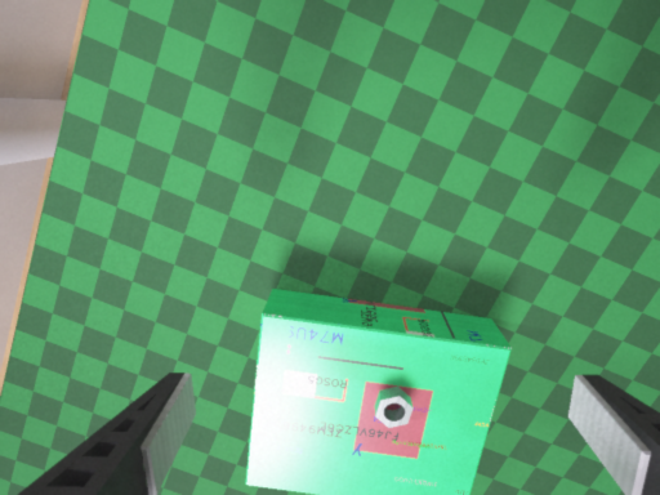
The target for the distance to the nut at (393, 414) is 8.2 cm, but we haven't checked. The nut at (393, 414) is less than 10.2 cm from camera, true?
no
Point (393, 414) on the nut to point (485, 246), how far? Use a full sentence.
As the crow flies, point (393, 414) on the nut to point (485, 246) is 7.7 cm.
